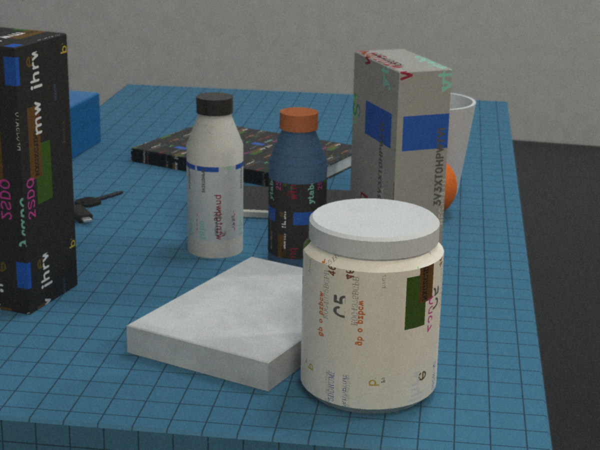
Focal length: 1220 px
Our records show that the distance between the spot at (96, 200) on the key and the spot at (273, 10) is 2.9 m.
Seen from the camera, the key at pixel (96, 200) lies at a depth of 1.126 m.
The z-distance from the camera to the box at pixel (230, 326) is 0.812 m.
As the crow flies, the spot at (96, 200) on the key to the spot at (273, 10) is 2.9 m.
